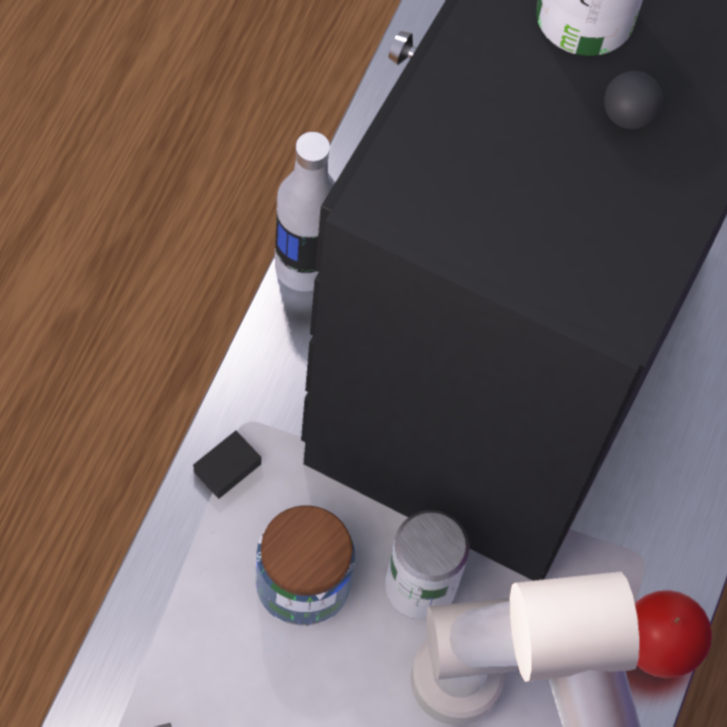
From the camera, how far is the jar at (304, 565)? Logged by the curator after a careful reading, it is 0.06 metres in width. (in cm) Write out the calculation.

True span ≈ 6.0 cm (from the question)
Edges: (257, 563), (353, 567)
Span in pixels = sqrt((353 - 257)^2 + (567 - 563)^2) = 96 px
Focal length ≈ 1930 px
Distance = focal length * true span / span in pixels = 1930 * 6.0 / 96 = 120.6 cm
